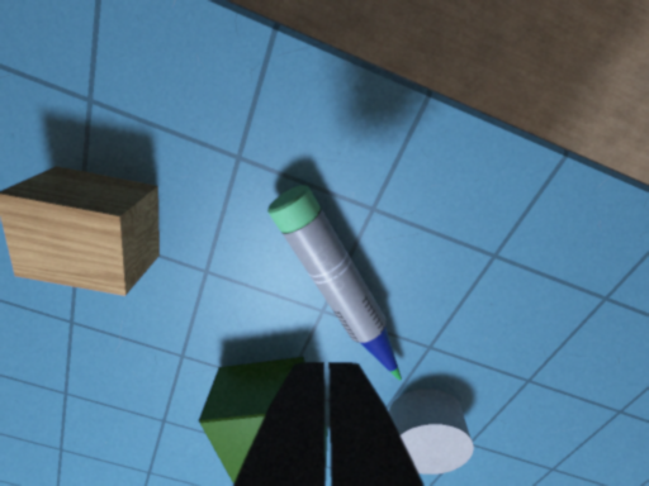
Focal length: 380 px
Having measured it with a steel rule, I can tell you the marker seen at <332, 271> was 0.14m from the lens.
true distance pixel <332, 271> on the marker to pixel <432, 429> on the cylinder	0.094m.
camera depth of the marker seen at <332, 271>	0.14m.
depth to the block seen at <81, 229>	0.123m.
